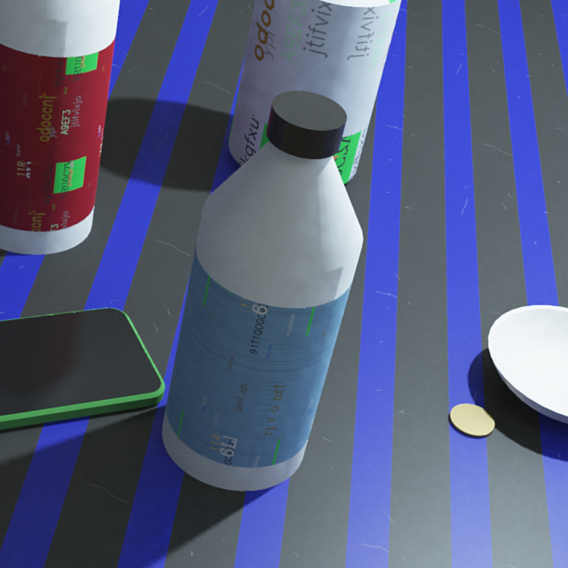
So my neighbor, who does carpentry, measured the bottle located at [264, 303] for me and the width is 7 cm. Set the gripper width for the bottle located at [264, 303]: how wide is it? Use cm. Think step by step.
Physical size ≈ 7.0 cm (your figure)
There's nothing to calculate: the width is 7.0 cm.
